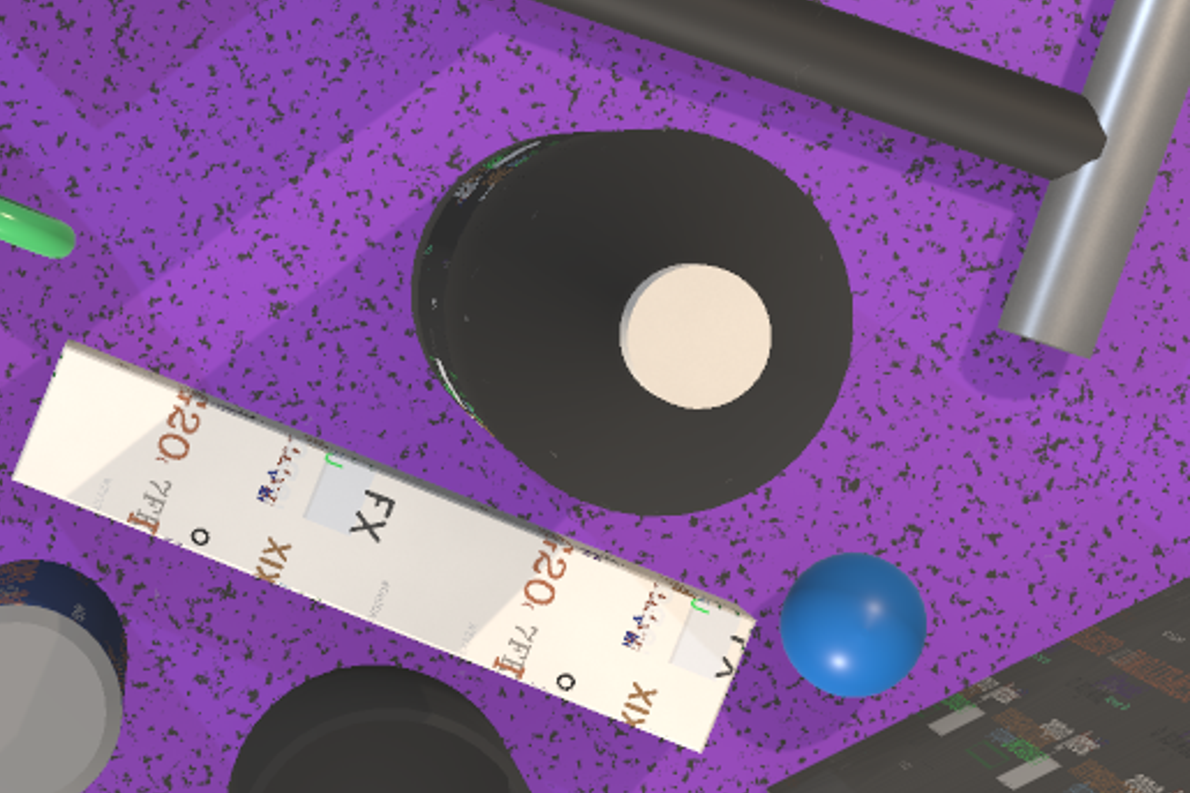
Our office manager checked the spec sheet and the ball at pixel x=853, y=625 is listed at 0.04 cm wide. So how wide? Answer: That 0.04 cm doesn't fit this picture. I'd estimate 0.04 meters.
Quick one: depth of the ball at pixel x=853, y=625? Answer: About 1.21 meters
